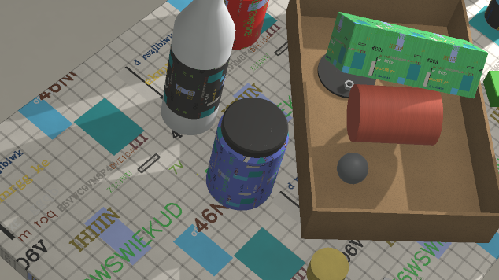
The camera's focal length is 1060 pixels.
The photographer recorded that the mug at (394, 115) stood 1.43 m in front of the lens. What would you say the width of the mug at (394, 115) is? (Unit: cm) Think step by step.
Distance = 143.0 cm (your figure)
Opposite edges: (393, 143), (396, 86)
Span in the image = sqrt((396 - 393)^2 + (143 - 86)^2) = 57 px
Physical span = distance * span in the image / focal length = 143.0 * 57 / 1060 = 7.7 cm
